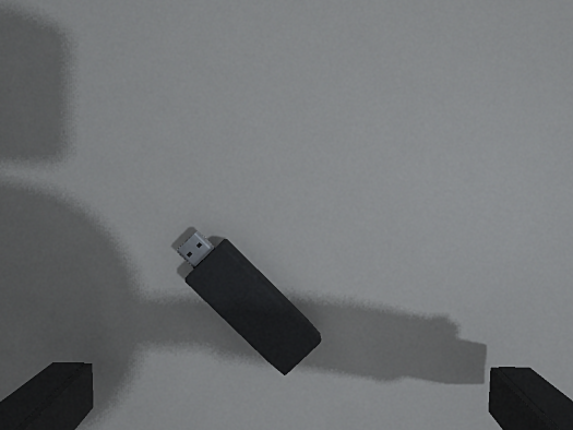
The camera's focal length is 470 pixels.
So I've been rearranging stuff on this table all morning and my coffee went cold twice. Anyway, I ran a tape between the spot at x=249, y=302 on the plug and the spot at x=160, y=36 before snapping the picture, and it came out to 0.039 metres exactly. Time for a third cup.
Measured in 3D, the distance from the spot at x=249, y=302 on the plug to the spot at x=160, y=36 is 0.039 metres.
